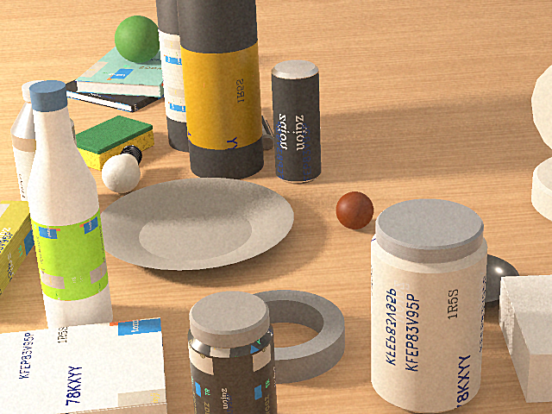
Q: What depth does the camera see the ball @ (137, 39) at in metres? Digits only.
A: 1.54
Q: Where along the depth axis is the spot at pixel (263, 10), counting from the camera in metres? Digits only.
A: 1.881
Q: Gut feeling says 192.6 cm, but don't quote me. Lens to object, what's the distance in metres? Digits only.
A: 1.881
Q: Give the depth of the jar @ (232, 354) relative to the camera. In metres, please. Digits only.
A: 0.798
